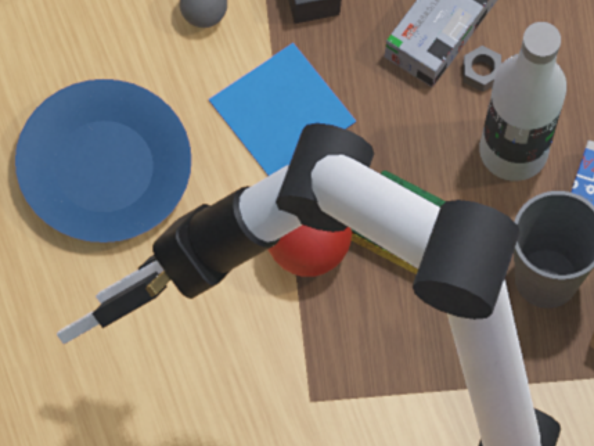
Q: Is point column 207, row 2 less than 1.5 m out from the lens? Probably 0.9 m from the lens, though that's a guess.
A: No.
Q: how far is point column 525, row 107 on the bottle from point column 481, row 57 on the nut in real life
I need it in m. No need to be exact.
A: It comes to 0.2 m.
